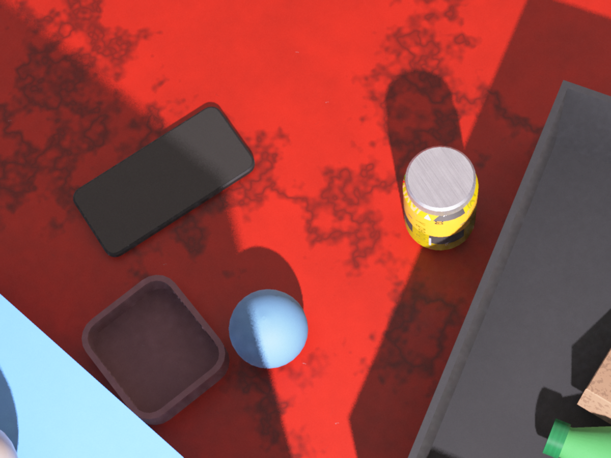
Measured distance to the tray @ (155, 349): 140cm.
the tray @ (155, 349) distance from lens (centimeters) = 140
